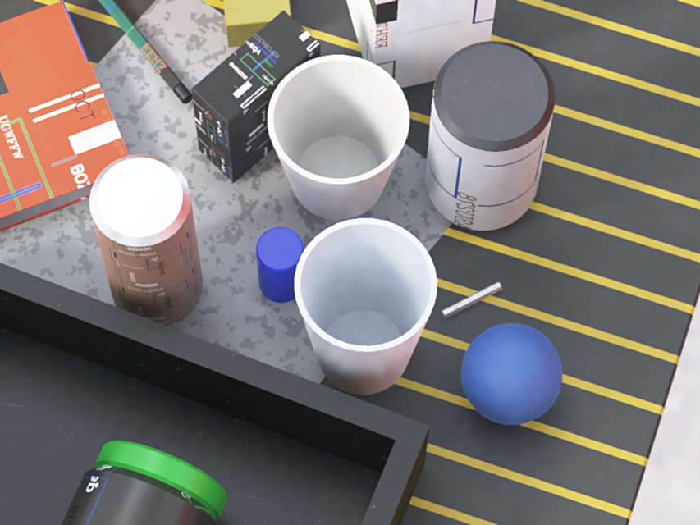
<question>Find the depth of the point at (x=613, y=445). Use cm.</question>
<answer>129.7 cm</answer>
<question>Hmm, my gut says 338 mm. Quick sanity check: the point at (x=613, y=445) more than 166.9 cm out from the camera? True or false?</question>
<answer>false</answer>
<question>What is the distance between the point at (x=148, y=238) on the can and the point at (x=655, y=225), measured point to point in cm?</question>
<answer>32.1 cm</answer>
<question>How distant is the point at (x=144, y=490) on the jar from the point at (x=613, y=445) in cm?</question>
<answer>27.4 cm</answer>
